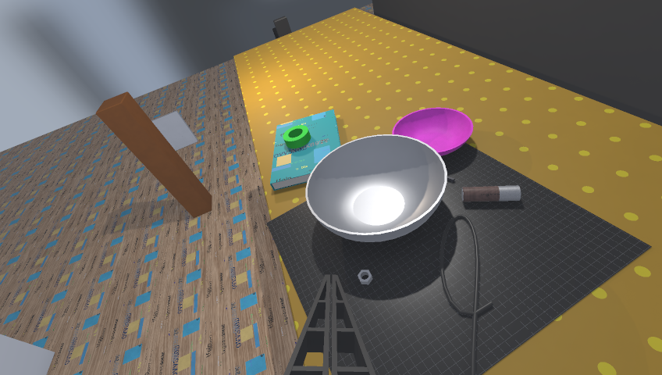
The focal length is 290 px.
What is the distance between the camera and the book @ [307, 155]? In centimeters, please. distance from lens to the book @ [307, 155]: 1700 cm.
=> It looks closer to 56.4 cm, so I'd double-check that 1700 cm.
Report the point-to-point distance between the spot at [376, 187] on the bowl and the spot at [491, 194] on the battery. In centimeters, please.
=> 16.6 cm
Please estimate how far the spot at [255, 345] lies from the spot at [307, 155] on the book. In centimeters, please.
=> 102 cm
